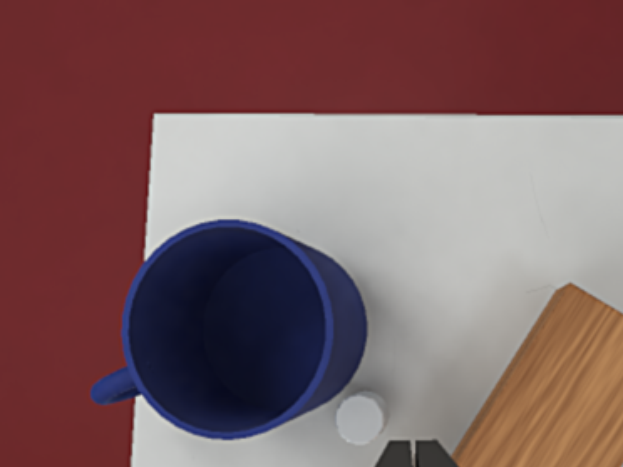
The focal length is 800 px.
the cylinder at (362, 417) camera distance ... 15 inches.
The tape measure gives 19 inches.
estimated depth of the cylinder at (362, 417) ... 19 inches.
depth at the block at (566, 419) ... 15.7 inches.
